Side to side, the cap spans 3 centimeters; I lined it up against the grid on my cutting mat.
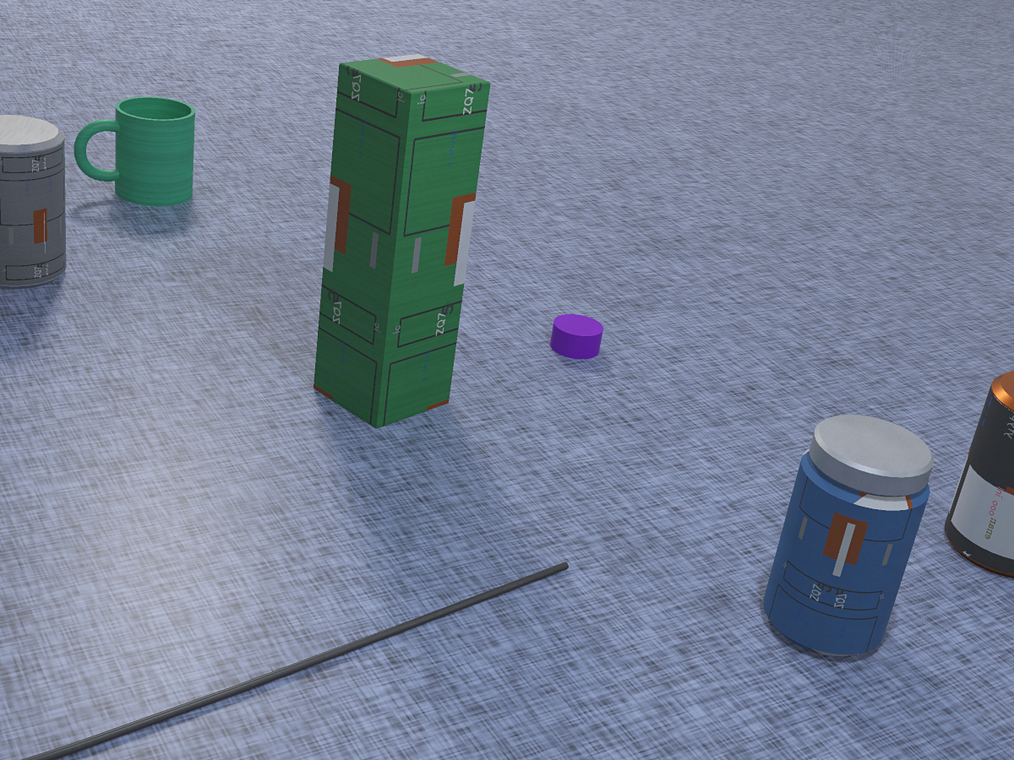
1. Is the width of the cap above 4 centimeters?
No.
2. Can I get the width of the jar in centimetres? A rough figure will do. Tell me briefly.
5 centimeters wide.
